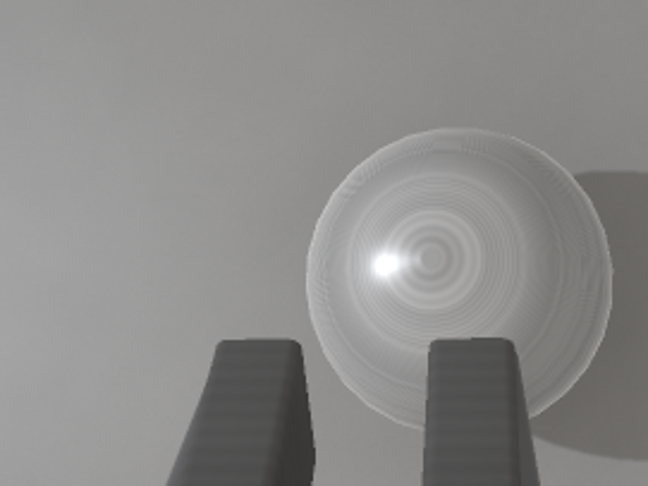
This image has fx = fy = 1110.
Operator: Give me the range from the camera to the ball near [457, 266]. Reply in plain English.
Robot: The depth is 184 millimeters.
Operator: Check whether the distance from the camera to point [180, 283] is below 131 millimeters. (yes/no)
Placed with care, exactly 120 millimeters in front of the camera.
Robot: yes
